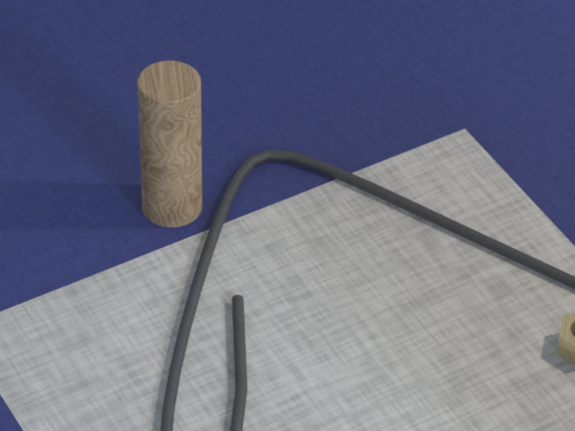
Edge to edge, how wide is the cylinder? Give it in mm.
Approximately 31 mm.
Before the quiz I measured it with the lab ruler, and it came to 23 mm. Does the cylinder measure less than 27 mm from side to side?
Yes.
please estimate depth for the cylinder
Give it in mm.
Approximately 823 mm.
